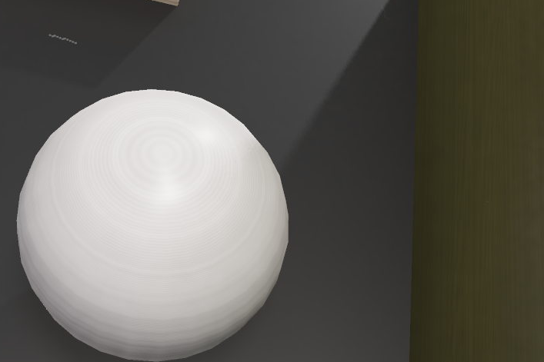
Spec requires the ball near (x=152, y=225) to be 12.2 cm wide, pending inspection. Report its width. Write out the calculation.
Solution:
Distance: about 34.7 cm
Edge pixels: (50, 313), (255, 137)
Span in pixels = sqrt((255 - 50)^2 + (313 - 137)^2) = 270 px
Focal length: about 1310 px
Physical span = distance * span in pixels / focal length = 34.7 * 270 / 1310 = 7.2 cm
